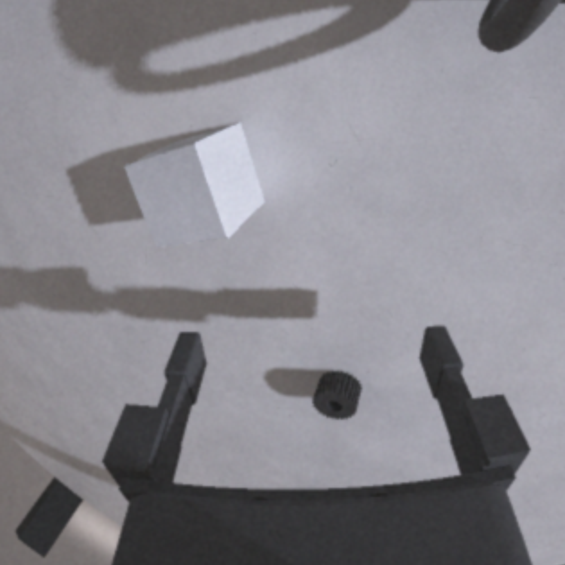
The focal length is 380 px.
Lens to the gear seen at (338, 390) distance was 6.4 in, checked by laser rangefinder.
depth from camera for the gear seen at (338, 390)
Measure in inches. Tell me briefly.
The range from the camera to the gear seen at (338, 390) is 6.4 in.
